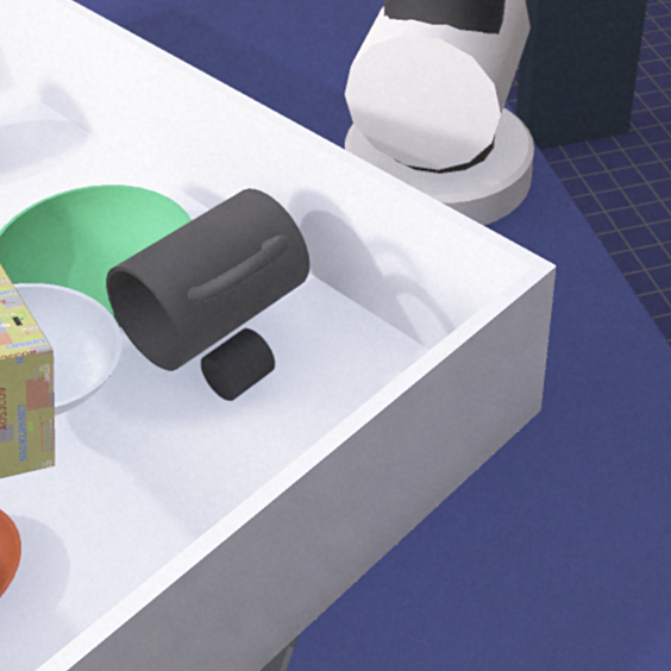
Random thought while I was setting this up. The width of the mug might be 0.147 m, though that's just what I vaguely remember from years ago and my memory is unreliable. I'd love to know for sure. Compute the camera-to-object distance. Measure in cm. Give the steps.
Actual size ≈ 7.0 cm
Edges: (177, 228), (240, 323)
Size in the image = √((240 − 177)² + (323 − 228)²) = 114 px
Focal length ≈ 1220 px
Depth = focal length × actual size / size in the image = 1220 × 7.0 / 114 = 74.9 cm
